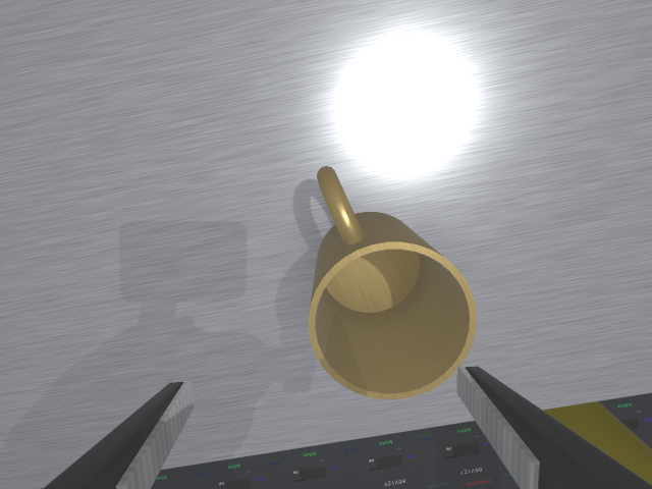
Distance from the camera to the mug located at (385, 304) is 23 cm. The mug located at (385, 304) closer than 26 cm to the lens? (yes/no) Yes.
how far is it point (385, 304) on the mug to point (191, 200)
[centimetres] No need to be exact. 12 cm.
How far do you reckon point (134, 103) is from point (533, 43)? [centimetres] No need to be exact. 21 cm.
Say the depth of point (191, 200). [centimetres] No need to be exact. 22 cm.
